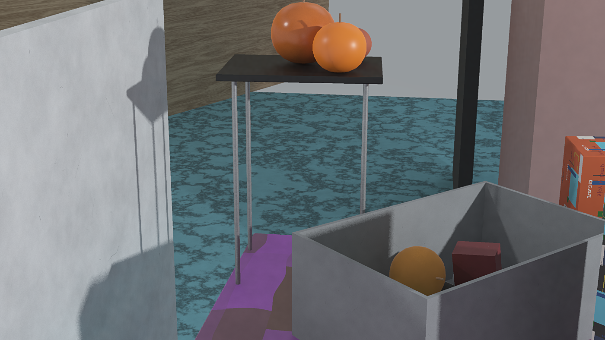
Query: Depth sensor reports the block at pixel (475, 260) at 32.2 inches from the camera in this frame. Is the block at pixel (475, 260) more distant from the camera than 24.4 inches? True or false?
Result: true
